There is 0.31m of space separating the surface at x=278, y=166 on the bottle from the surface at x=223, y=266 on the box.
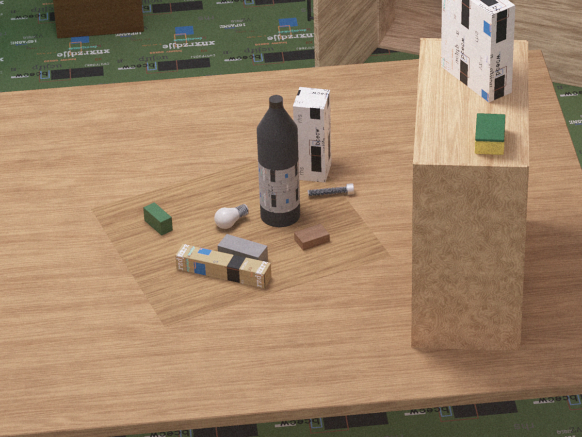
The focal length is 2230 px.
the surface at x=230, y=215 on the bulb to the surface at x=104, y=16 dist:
2.5m
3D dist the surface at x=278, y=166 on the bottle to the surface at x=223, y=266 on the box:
0.31m
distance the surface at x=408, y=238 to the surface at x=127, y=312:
0.8m
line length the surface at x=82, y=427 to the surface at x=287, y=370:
0.54m
